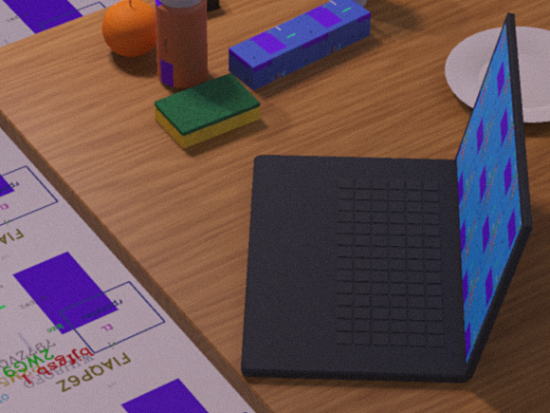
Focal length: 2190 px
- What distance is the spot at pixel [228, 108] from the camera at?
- About 254 centimetres.
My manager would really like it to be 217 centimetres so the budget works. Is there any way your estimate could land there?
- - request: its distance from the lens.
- About 254 centimetres.
